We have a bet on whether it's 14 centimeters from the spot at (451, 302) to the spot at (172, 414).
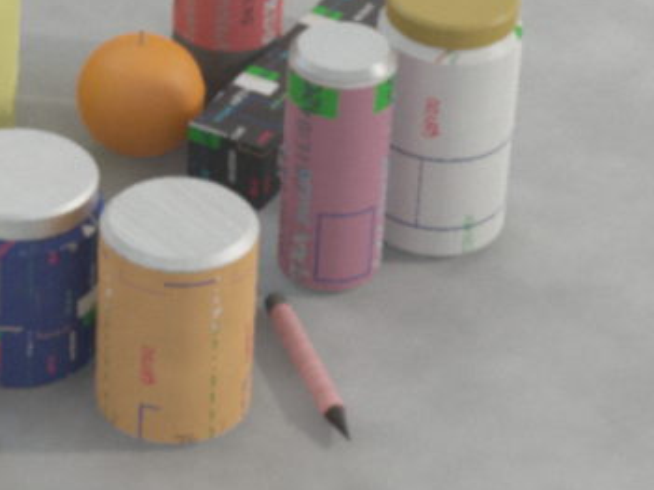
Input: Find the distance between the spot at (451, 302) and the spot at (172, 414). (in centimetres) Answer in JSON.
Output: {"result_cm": 19}
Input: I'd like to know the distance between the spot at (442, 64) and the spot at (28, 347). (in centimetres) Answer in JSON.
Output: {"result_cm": 25}
